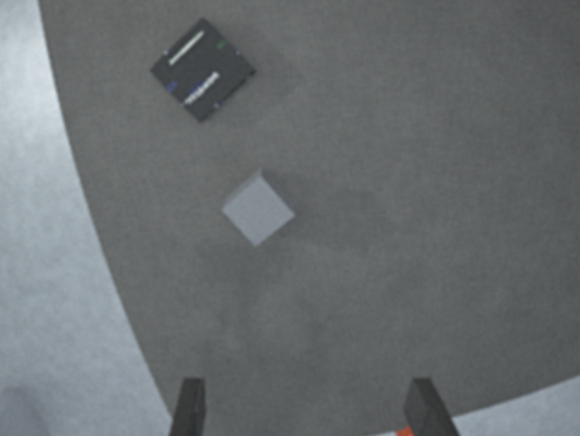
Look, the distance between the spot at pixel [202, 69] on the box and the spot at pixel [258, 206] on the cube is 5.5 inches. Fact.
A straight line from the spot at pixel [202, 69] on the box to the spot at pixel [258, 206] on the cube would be 5.5 inches long.
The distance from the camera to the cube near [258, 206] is 14.4 inches.
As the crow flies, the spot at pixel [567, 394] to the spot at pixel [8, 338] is 114.3 inches.
